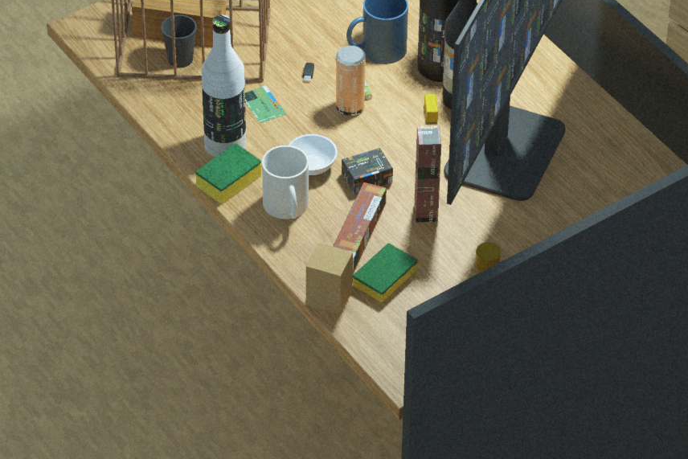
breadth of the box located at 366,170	0.3 feet
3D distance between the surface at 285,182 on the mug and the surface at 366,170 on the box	0.6 feet
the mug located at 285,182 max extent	0.4 feet
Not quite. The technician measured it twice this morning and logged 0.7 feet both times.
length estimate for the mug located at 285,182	0.7 feet
